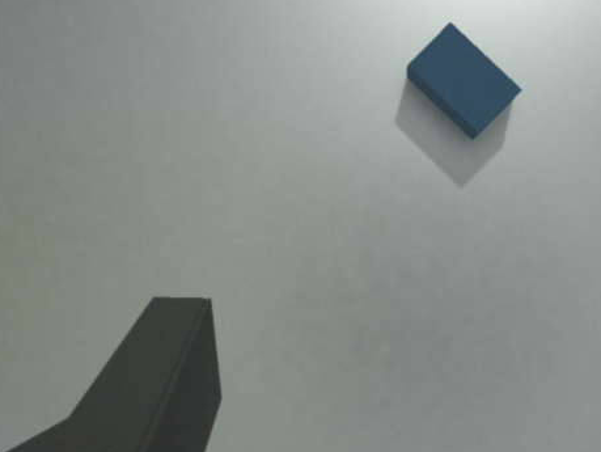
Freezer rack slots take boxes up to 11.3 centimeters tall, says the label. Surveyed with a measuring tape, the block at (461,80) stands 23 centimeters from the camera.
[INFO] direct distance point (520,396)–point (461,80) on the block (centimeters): 13
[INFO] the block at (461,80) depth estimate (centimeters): 23
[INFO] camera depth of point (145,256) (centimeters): 27.4
